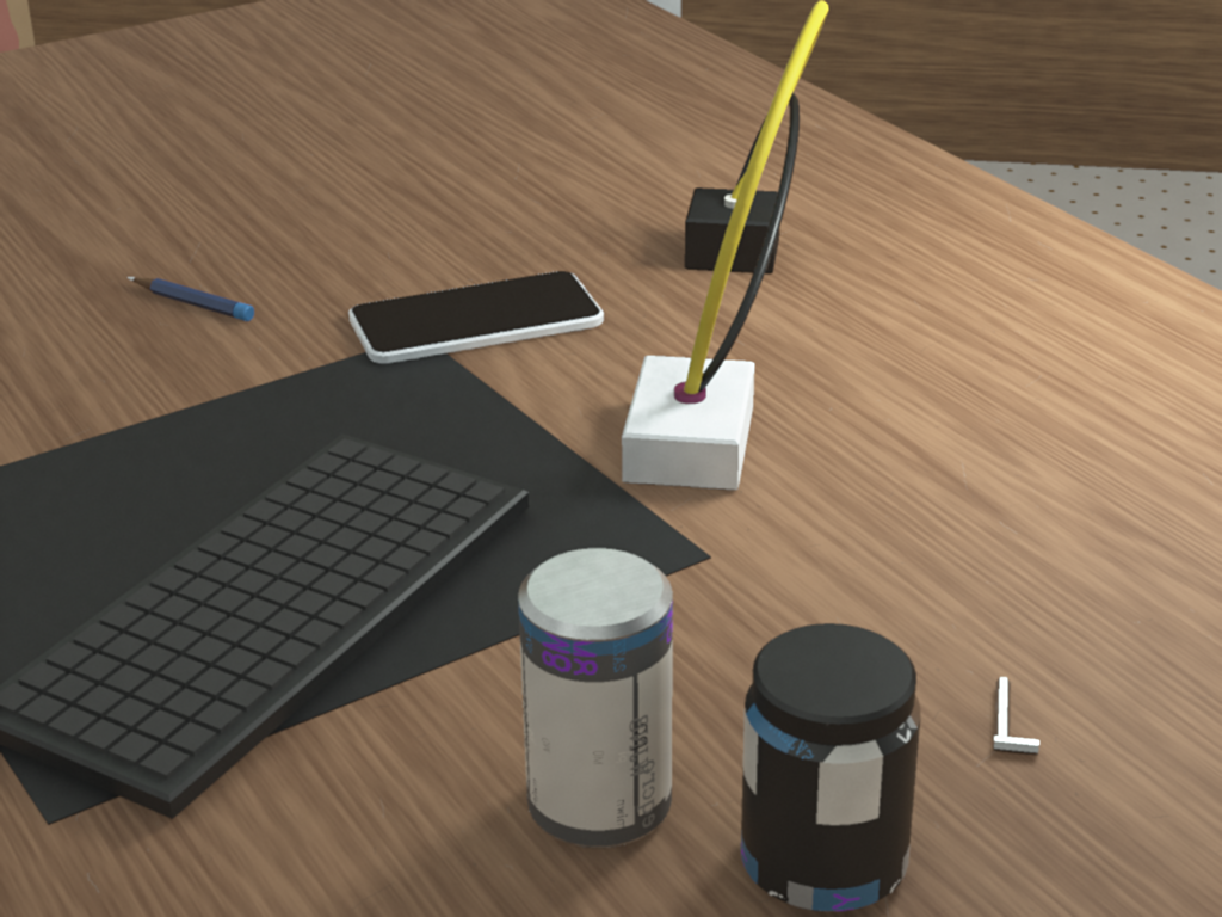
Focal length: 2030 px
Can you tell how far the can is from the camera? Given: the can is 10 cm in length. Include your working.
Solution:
Actual size ~ 10.0 cm (from the question)
Edge pixels: (595, 548), (595, 847)
Size in pixels = 847 - 548 = 299 px
Distance from the camera = focal length * actual size / size in pixels = 2030 * 10.0 / 299 = 67.9 cm
